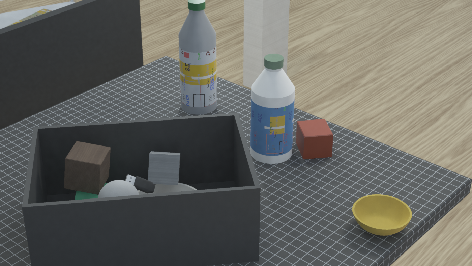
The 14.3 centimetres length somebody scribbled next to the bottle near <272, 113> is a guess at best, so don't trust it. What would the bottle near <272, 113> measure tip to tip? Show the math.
Distance from the camera ≈ 127.2 cm
Edge pixels: (271, 163), (274, 53)
Size in the image = √((274 - 271)² + (163 - 53)²) = 110 px
Focal length ≈ 800 px
Real size = distance from the camera × size in the image / focal length = 127.2 × 110 / 800 = 17.5 cm
